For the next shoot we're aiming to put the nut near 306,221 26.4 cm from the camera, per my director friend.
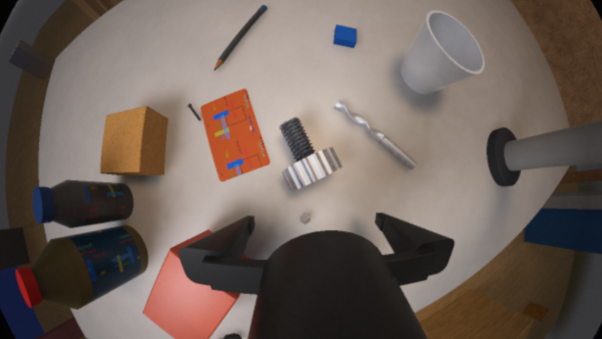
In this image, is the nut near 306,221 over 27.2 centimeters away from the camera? no
